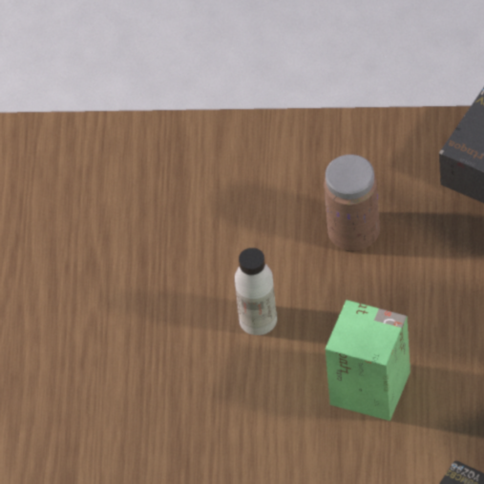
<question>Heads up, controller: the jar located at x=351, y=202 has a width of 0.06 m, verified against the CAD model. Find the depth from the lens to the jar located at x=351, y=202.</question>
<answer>5.25 m</answer>
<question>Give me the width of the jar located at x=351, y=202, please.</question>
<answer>0.06 m</answer>
